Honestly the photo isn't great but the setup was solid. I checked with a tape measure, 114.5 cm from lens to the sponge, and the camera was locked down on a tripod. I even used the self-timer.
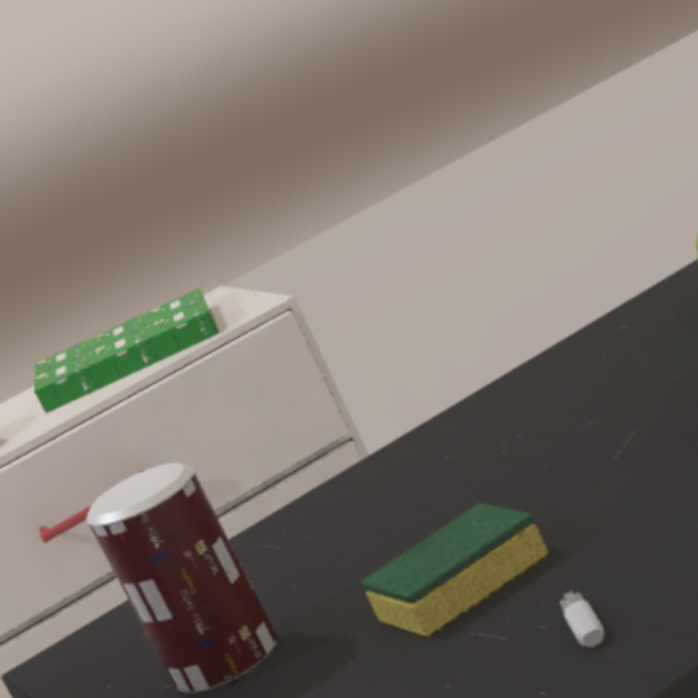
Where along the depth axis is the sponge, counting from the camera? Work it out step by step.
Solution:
Distance ~ 114.5 cm (as stated)
There's nothing to calculate: the depth is 114.5 cm.
